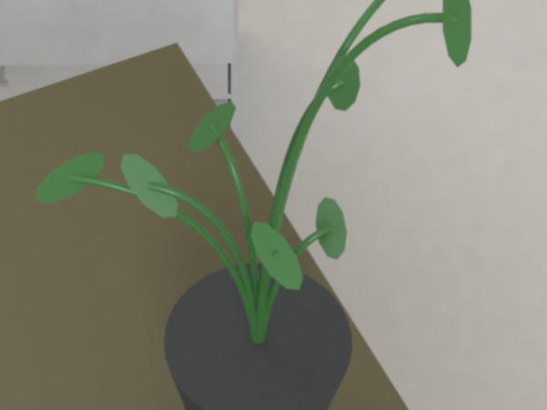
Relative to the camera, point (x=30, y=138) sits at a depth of 954 millimetres.
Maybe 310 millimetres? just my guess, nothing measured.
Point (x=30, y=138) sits 954 millimetres from the camera.
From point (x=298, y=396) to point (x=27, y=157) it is 305 millimetres.
